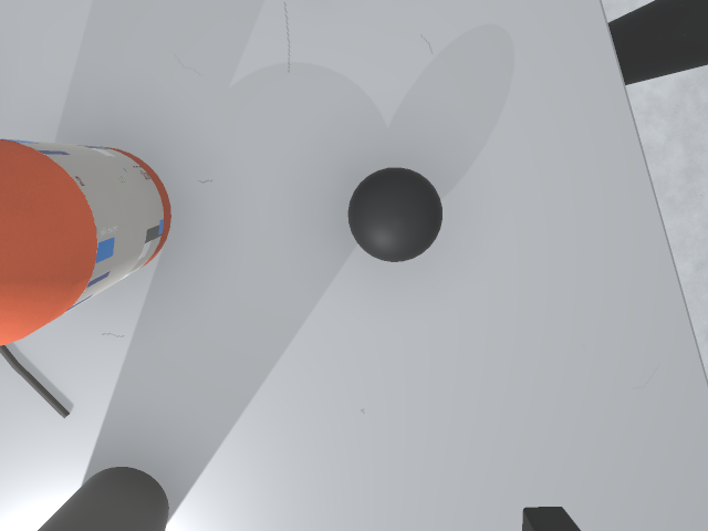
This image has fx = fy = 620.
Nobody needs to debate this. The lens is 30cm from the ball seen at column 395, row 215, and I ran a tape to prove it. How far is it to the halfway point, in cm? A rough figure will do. 15cm
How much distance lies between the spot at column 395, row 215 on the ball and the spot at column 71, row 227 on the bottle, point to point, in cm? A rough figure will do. about 15cm
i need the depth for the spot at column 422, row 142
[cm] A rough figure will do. about 34cm
